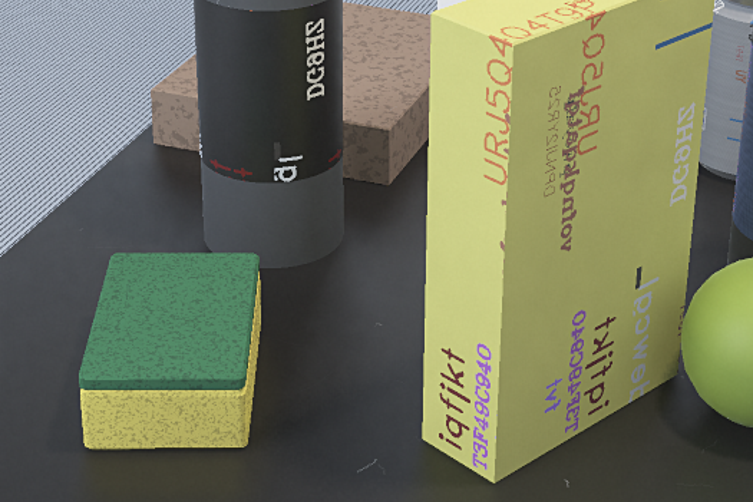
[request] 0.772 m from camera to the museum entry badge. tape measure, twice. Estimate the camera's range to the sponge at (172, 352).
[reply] 0.612 m
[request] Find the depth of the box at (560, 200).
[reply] 0.571 m
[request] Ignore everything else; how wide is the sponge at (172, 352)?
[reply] 0.062 m
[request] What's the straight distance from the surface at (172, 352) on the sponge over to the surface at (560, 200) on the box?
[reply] 0.15 m
